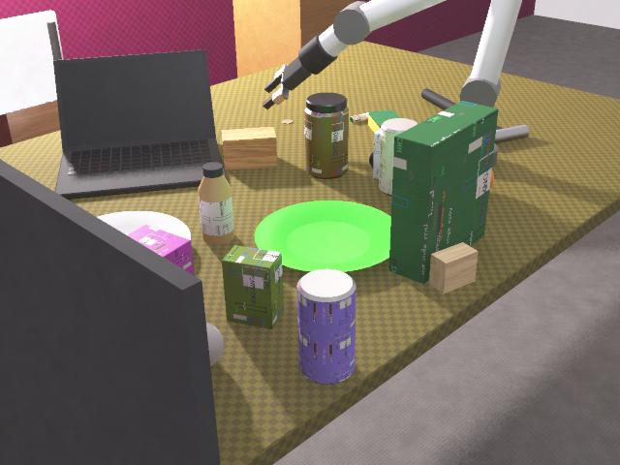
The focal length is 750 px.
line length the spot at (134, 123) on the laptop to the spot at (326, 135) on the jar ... 42.2 cm
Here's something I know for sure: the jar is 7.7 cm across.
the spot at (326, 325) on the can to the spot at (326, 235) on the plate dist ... 36.7 cm
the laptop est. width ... 30.5 cm
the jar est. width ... 7.7 cm
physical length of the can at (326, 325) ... 13.4 cm
